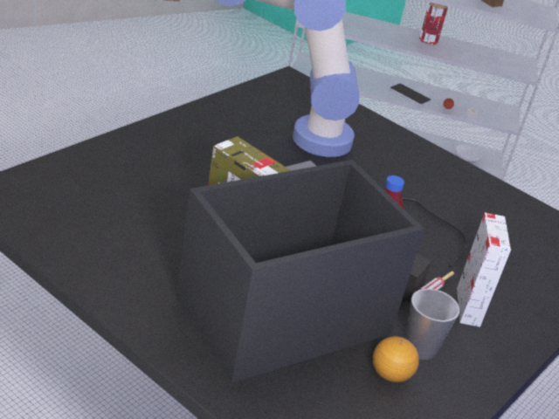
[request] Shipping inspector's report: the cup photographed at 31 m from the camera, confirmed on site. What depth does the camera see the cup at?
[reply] 31 m can't be right. It looks like about 1.36 m.
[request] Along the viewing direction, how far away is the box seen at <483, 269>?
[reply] 1.43 m.
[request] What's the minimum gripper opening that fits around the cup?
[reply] 0.07 m.
